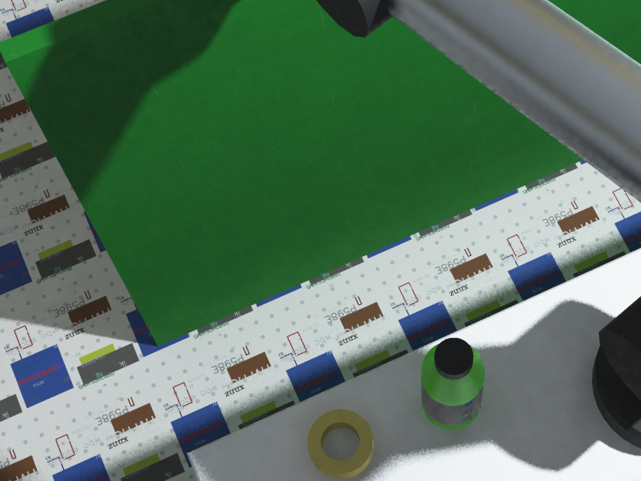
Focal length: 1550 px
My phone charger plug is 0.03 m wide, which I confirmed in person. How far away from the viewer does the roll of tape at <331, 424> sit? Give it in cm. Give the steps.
True span: about 5.3 cm
Opposite edges: (307, 444), (373, 444)
Apparent span = 373 - 307 = 66 px
Distance from the camera = focal length * true span / apparent span = 1550 * 5.3 / 66 = 124.5 cm
